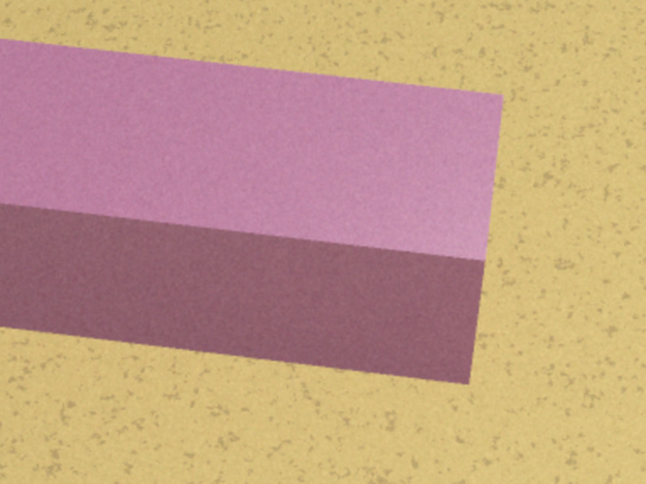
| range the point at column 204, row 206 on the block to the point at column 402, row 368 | 5 cm |
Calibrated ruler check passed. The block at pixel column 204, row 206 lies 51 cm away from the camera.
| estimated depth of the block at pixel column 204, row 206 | 51 cm |
